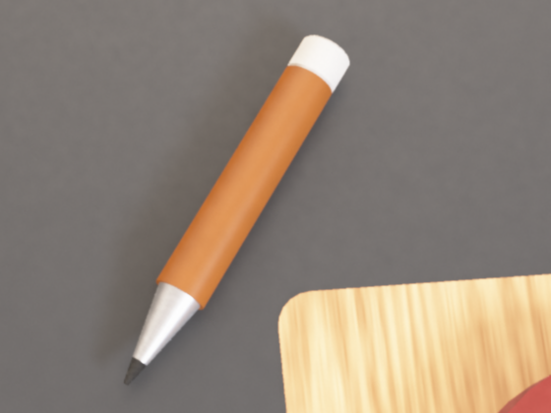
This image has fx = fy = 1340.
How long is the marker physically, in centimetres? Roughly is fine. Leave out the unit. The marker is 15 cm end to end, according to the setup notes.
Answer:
15
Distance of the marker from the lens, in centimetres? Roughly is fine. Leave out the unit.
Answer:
49
